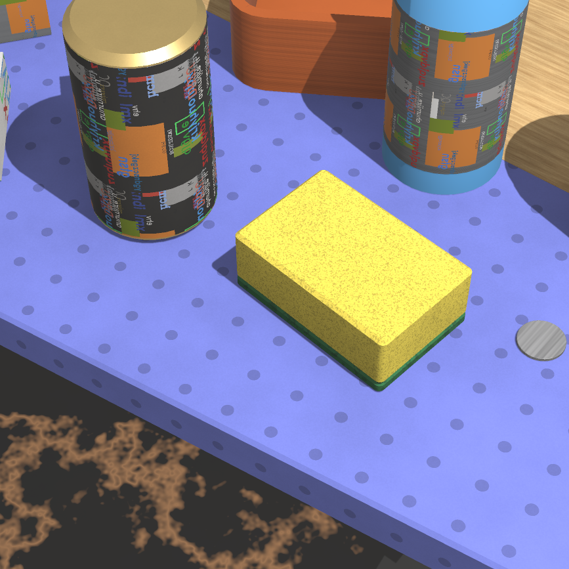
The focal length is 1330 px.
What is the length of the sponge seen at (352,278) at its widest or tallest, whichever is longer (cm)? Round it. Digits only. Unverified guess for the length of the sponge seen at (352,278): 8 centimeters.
10
